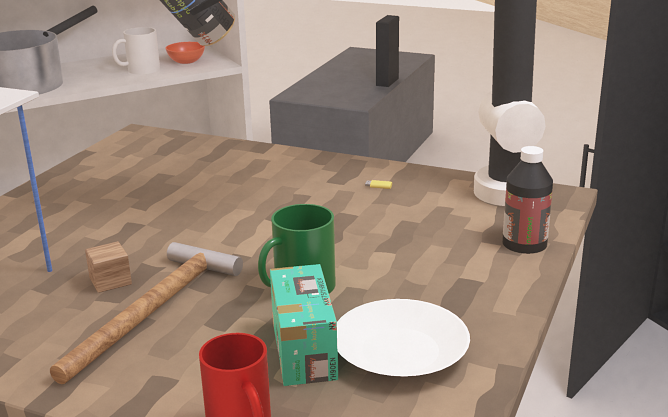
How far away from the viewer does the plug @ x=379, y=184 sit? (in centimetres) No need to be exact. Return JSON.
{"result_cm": 148}
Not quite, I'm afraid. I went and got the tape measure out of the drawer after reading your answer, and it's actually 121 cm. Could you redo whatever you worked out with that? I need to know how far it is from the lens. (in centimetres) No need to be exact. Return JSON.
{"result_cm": 121}
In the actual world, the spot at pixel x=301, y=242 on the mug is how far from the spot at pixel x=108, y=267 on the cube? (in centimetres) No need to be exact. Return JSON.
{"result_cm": 22}
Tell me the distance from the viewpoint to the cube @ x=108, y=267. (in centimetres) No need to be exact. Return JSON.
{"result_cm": 97}
